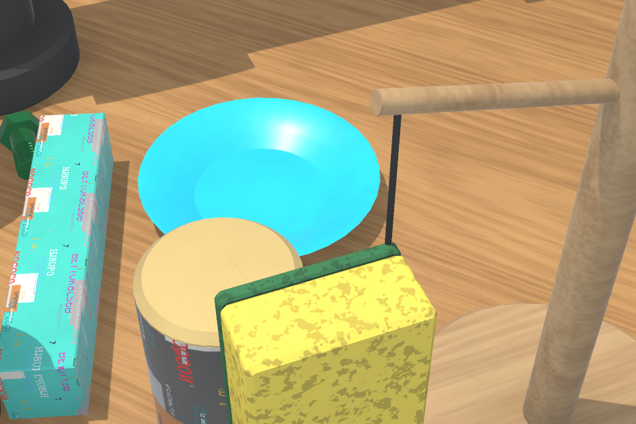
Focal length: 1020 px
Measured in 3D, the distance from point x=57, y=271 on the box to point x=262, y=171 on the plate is 15.9 centimetres.
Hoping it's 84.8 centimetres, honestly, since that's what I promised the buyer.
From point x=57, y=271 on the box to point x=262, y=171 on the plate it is 15.9 centimetres.
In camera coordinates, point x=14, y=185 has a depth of 63.7 centimetres.
